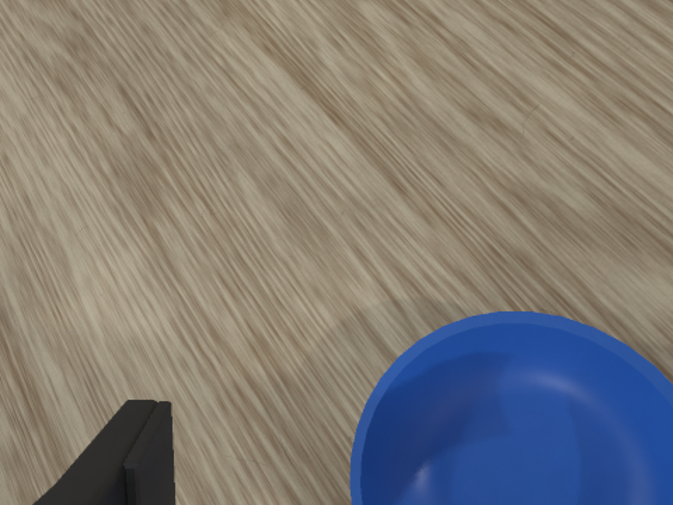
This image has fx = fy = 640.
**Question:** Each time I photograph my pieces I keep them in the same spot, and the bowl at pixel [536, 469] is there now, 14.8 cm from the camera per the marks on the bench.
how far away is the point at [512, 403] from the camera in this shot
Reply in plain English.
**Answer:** 15.3 cm.

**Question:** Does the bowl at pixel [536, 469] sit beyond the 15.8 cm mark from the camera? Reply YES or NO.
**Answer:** NO

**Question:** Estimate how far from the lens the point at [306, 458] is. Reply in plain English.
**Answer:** The depth is 17.6 cm.

